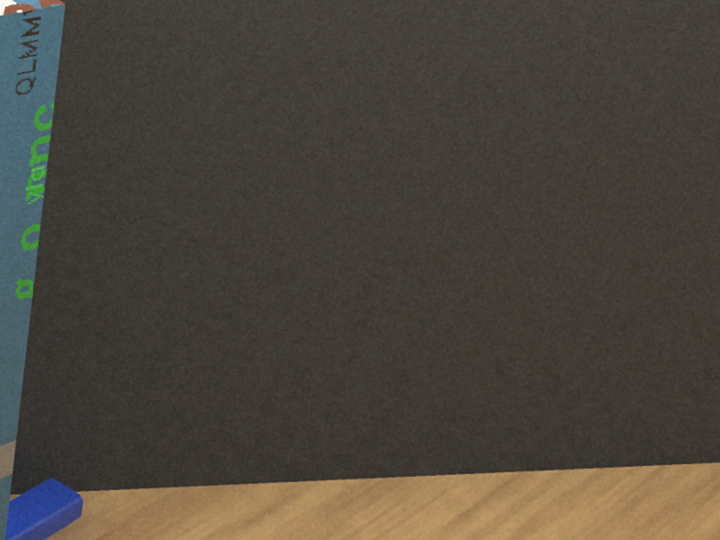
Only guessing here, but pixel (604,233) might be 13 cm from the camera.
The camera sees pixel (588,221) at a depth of 50 cm.
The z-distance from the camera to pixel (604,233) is 50 cm.
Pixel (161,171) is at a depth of 44 cm.
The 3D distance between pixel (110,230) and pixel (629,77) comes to 15 cm.
